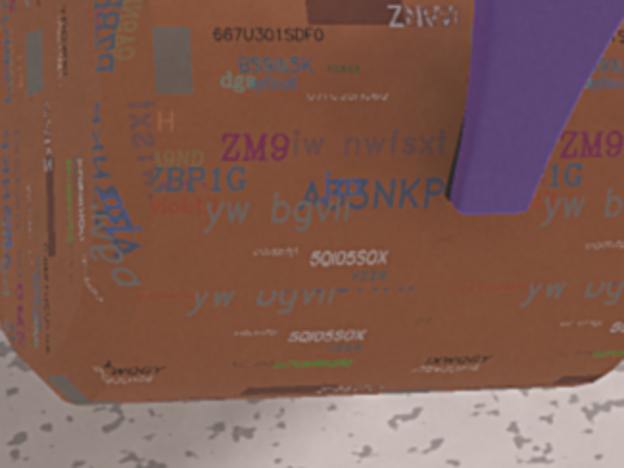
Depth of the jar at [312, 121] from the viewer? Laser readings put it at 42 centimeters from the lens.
42 centimeters
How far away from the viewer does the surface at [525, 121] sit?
roughly 41.3 centimeters
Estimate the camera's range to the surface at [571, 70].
roughly 40.8 centimeters
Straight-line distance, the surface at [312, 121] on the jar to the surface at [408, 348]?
roughly 4.2 centimeters
